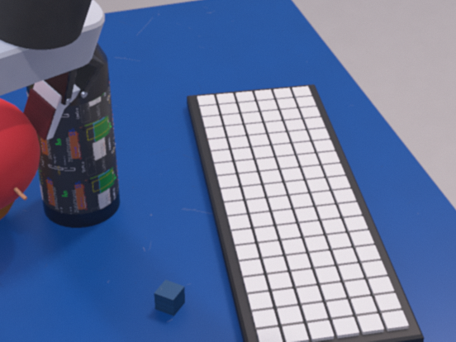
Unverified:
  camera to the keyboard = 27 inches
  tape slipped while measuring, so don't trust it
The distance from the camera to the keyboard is 34 inches.
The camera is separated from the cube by 31 inches.
